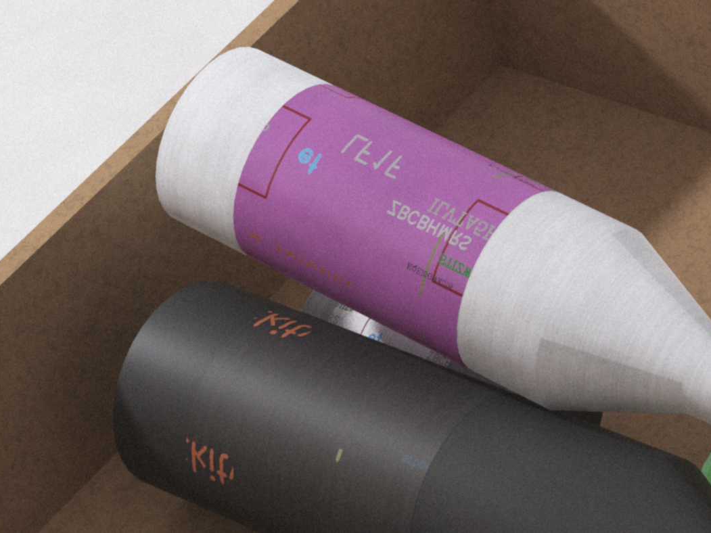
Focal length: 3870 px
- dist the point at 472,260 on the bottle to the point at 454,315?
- 0.02 m.
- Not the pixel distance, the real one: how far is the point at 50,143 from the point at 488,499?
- 0.44 m.
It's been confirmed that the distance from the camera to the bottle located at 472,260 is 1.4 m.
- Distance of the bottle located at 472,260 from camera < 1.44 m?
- Yes.
